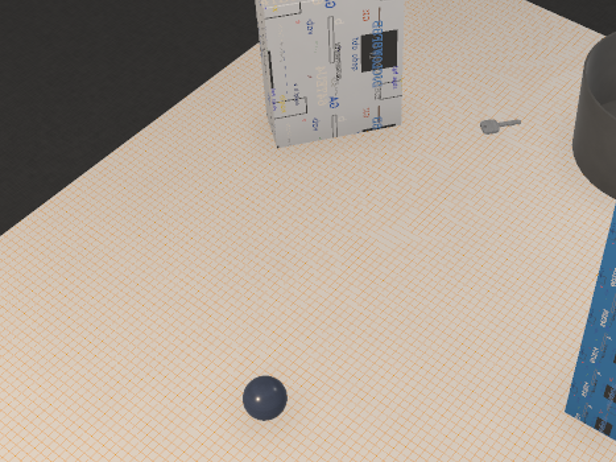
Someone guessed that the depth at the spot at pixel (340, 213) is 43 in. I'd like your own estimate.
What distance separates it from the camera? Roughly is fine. It's 48 in away.
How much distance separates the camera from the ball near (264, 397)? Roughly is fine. Somewhere near 40 in.
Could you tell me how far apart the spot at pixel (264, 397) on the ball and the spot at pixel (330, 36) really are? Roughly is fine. 16 in or so.
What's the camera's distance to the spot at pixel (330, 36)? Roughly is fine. Close to 47 in.
